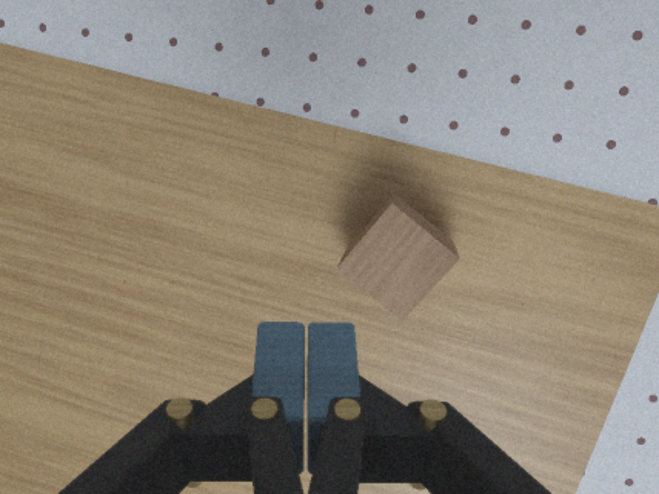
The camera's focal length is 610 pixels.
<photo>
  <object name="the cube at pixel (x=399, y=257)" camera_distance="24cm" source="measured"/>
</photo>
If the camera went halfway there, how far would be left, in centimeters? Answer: That would be 12 centimetres.
